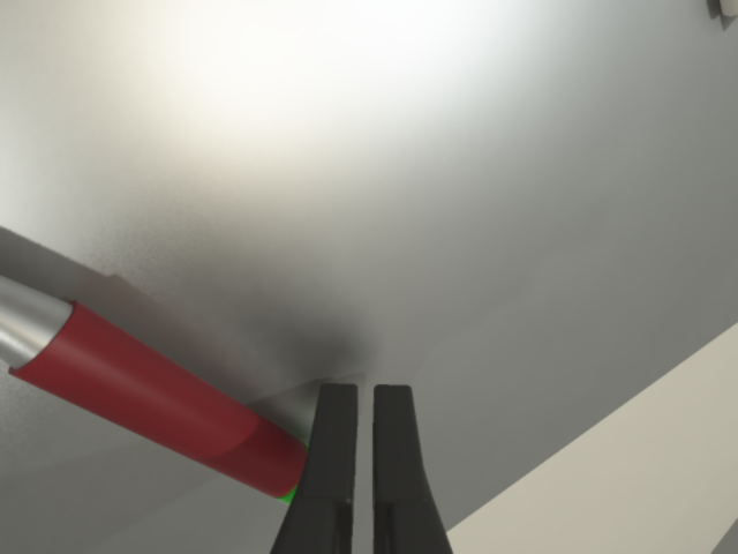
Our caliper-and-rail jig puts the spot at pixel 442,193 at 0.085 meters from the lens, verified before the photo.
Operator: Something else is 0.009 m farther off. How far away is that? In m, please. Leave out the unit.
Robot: 0.094
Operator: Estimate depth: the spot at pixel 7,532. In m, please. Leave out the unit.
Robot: 0.076
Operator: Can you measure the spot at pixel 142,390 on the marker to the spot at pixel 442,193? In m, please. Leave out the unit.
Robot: 0.063
